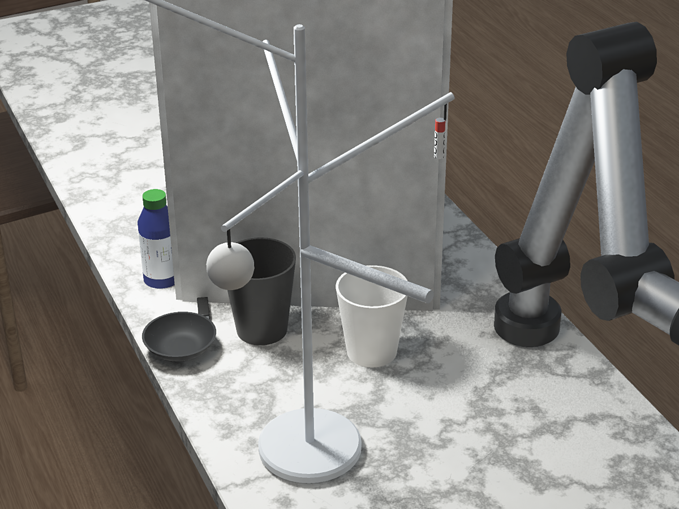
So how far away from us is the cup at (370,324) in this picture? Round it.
163 centimetres

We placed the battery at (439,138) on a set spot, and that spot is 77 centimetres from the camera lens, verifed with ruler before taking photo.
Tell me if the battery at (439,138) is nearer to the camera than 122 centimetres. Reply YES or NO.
YES

